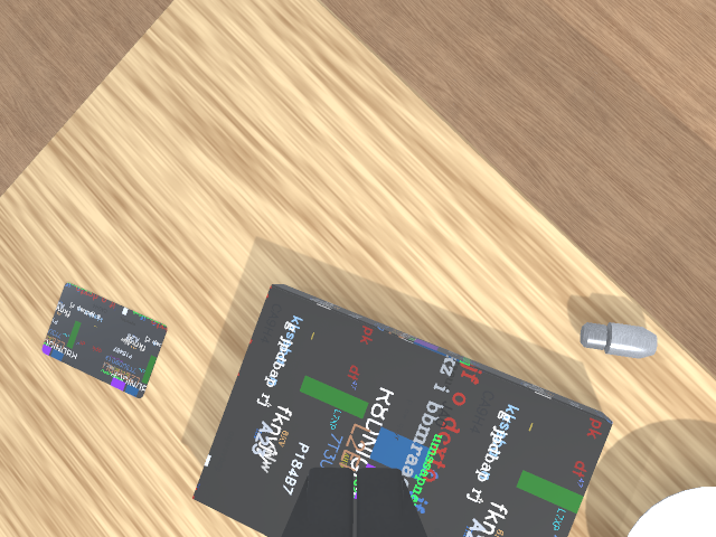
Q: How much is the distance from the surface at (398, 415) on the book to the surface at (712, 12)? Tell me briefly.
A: The distance is about 90.5 centimetres.
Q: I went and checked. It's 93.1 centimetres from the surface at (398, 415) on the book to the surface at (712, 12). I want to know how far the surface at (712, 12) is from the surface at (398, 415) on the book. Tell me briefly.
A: No need to estimate: it's 93.1 centimetres.
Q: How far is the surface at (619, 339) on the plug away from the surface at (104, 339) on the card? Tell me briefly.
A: Straight line: 34.1 centimetres.
